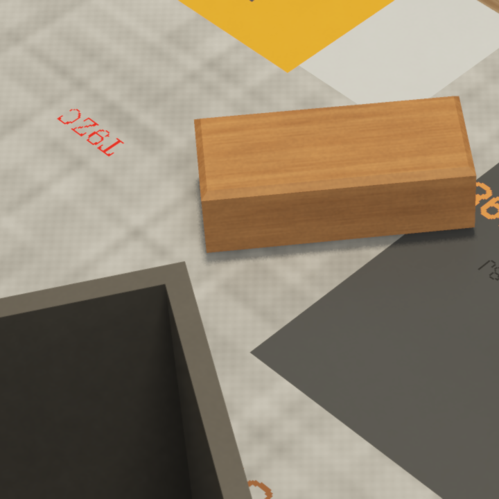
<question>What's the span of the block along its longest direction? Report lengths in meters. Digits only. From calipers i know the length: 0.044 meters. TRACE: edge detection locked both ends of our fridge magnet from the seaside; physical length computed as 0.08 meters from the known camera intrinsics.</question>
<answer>0.044</answer>
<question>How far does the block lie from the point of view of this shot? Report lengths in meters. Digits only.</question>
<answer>0.34</answer>
